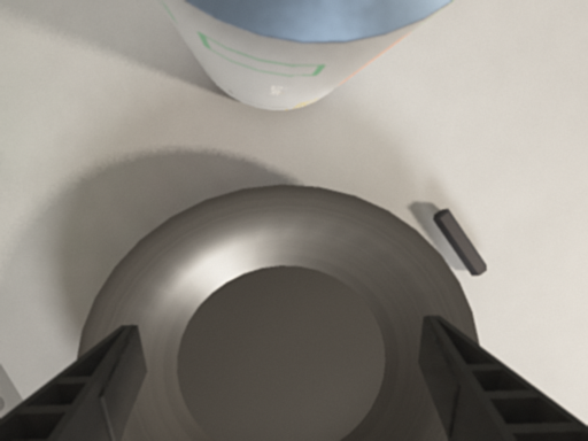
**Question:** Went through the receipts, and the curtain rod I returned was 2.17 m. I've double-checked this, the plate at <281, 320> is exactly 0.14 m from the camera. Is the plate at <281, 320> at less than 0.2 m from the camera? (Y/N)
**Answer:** Y

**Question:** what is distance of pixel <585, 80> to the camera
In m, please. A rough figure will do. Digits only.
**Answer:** 0.14

